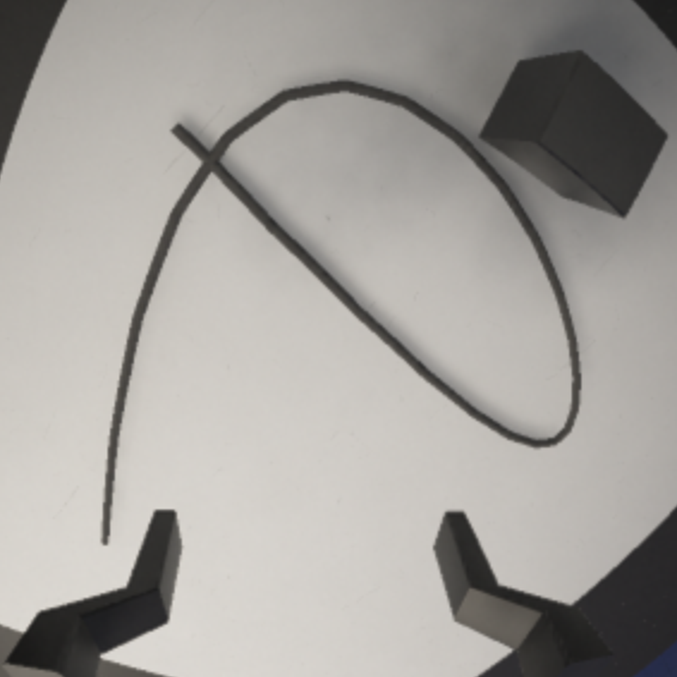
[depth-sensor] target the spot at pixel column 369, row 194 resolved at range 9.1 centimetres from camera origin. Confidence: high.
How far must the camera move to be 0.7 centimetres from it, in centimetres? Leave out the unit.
8.4
